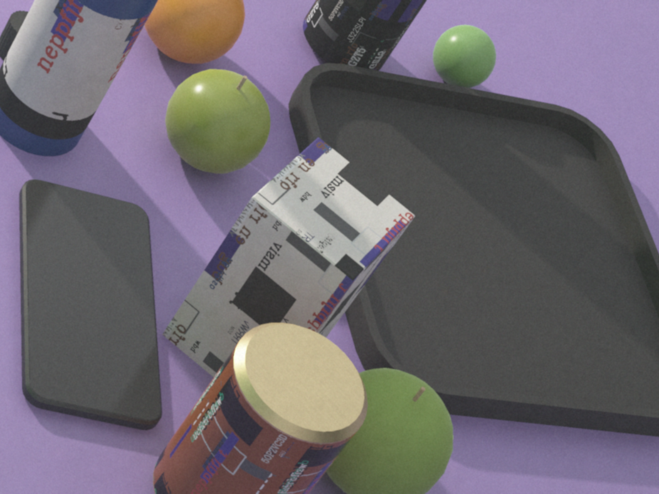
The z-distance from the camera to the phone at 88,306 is 47.6 inches.
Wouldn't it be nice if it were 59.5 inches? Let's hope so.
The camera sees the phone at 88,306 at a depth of 47.6 inches.
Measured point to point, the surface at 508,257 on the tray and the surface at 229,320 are 10.7 inches apart.
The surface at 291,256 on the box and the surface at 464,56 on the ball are 14.2 inches apart.
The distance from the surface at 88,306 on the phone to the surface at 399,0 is 13 inches.
